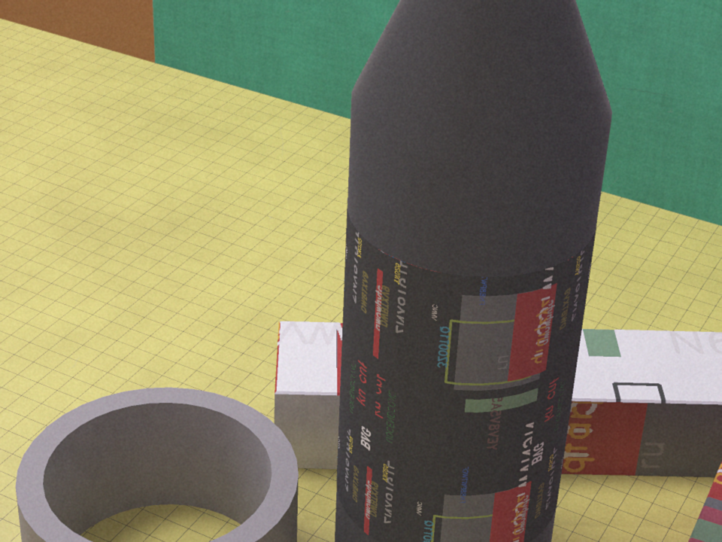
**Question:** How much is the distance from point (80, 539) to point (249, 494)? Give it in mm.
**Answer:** 82 millimetres

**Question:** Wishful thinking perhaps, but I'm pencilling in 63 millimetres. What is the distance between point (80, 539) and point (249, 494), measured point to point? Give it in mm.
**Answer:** 82 millimetres

